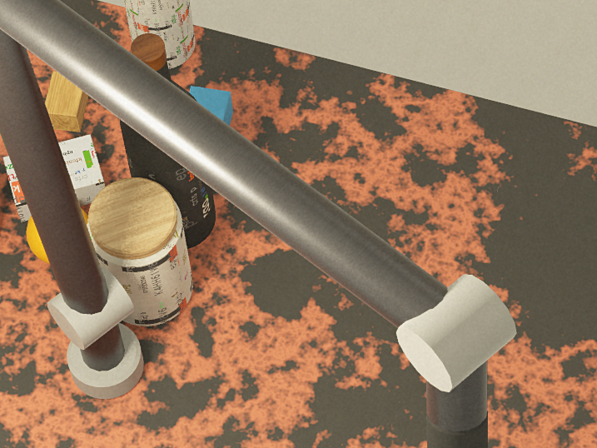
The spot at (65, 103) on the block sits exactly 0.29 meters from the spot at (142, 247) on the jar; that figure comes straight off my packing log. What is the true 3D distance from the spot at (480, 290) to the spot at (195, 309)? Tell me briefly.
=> 0.72 meters
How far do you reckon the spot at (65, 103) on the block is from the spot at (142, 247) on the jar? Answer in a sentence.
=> I get 0.29 meters.
